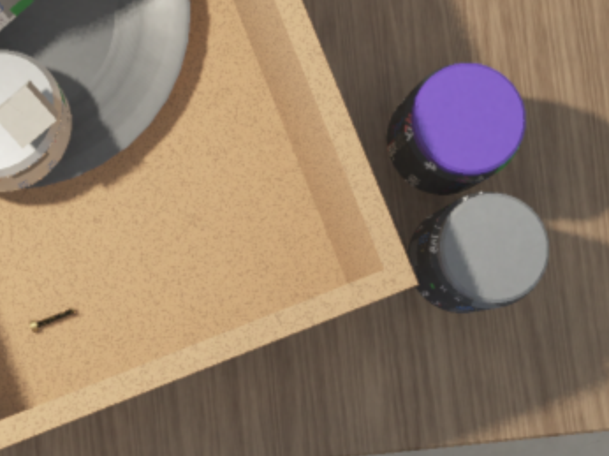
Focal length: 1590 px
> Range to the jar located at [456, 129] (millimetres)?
About 951 mm.
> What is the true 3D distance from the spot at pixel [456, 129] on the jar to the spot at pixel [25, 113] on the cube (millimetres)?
Roughly 255 mm in a straight line.
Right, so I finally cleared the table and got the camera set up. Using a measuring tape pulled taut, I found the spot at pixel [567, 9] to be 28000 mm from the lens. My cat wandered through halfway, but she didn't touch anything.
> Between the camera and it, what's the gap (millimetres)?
28000 mm can't be right. It looks like about 1068 mm.
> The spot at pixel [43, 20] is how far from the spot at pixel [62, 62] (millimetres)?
My estimate is 31 mm.
